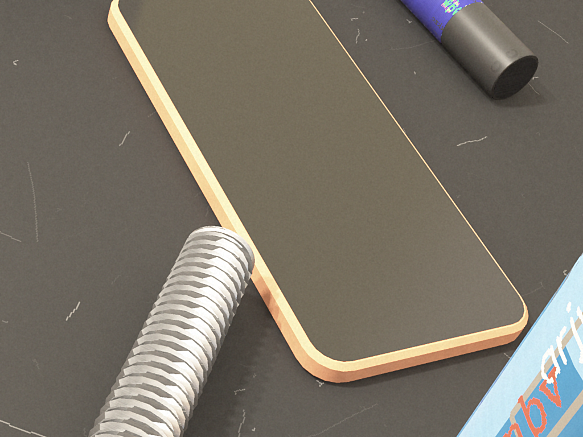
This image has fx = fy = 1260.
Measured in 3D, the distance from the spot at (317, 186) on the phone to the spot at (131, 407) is 11.6 cm.
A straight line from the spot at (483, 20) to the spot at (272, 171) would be 11.8 cm long.
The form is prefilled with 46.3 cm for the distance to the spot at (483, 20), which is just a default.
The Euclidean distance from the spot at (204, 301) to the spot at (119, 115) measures 9.6 cm.
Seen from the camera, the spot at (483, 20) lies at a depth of 44.6 cm.
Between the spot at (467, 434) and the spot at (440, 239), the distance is 13.9 cm.
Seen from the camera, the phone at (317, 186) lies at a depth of 37.5 cm.
